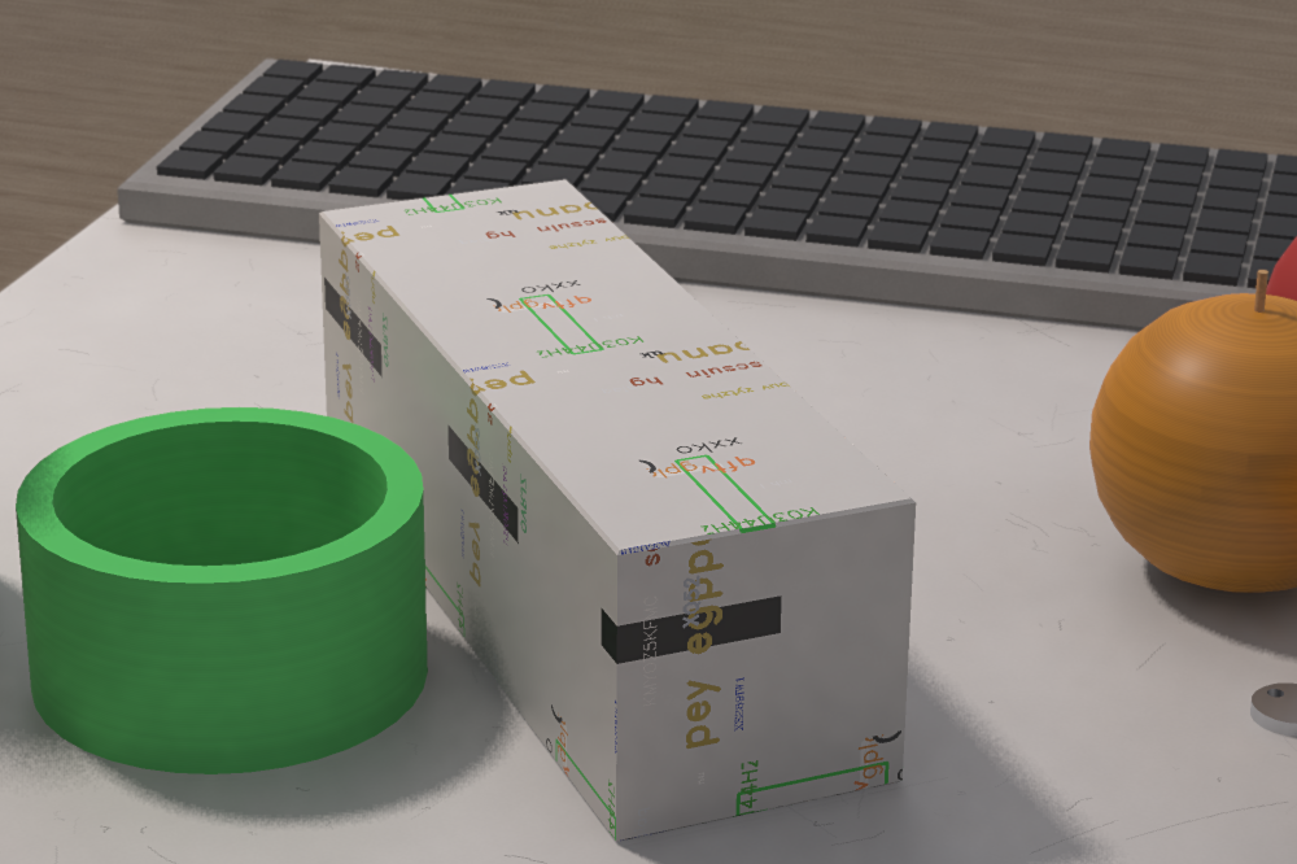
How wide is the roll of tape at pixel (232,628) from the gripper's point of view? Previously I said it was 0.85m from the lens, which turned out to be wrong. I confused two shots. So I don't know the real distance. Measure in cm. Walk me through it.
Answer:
Distance ≈ 74.0 cm
Opposite edges: (23, 595), (425, 585)
Size in pixels = sqrt((425 - 23)^2 + (595 - 585)^2) = 402 px
Focal length ≈ 3260 px
Actual size = distance * size in pixels / focal length = 74.0 * 402 / 3260 = 9.1 cm
